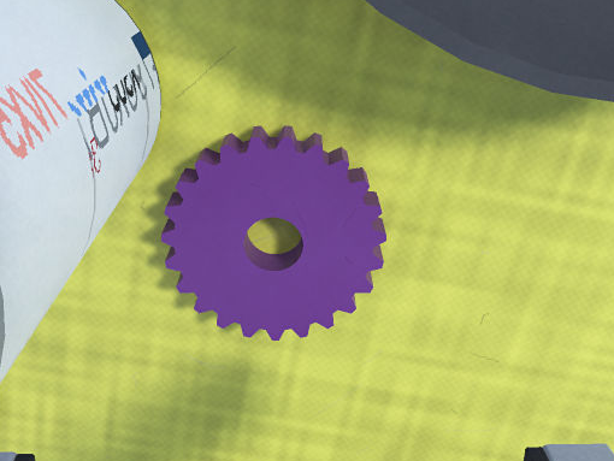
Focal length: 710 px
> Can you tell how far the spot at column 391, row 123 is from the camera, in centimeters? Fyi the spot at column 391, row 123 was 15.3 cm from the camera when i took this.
15.3
